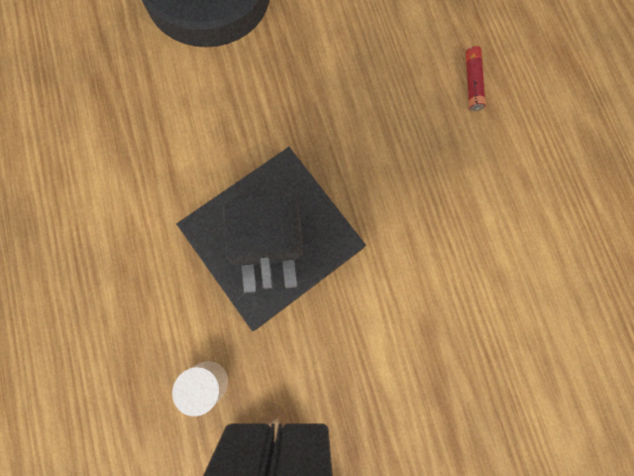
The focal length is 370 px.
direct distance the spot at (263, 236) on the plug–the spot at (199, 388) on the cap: 9 cm
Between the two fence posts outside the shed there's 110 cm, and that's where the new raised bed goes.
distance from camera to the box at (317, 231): 21.9 cm
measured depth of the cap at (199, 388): 19.7 cm
